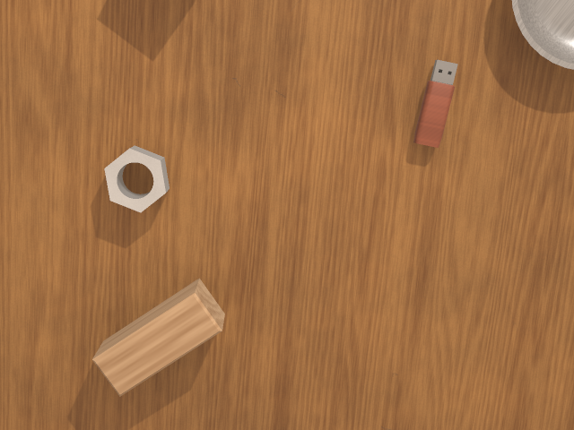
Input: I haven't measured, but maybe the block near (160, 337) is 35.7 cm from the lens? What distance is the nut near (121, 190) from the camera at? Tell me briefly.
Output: The camera is 41.1 cm from the nut near (121, 190).
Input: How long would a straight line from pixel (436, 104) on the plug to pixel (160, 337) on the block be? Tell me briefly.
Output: Looks like 20.3 cm.
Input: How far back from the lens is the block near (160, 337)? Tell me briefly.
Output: Estimated at 40.8 cm.
